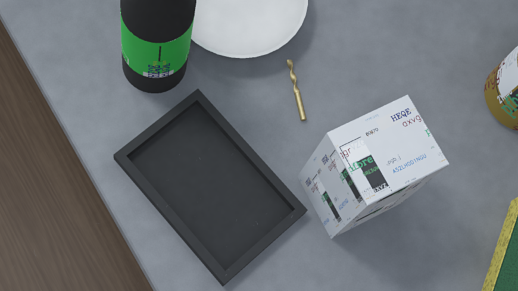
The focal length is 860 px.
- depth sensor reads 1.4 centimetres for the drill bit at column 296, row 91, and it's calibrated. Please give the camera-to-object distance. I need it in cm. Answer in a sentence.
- It looks closer to 80.4 centimetres, so I'd double-check that 1.4 centimetres.
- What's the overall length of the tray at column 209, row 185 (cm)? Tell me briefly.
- Roughly 14.7 centimetres at its longest.
